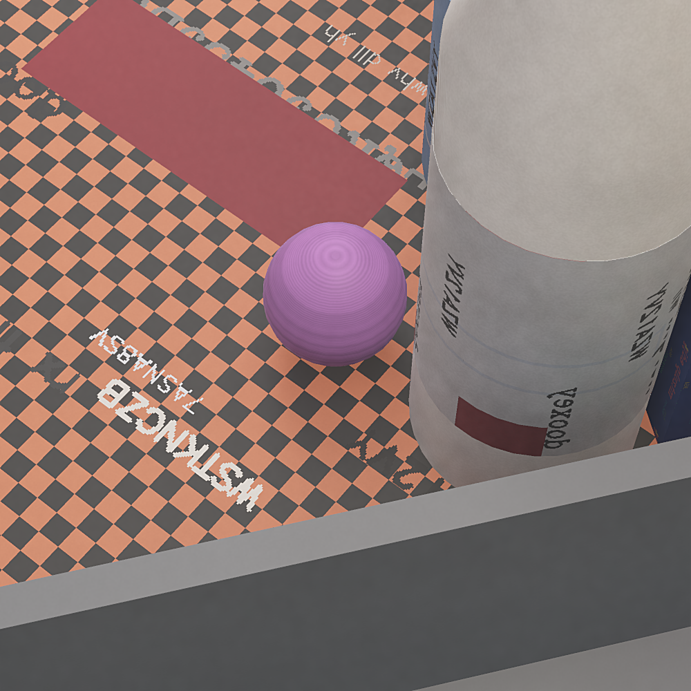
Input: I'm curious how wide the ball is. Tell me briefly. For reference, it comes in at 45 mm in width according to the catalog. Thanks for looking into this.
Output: Based on your figure, 45 mm.
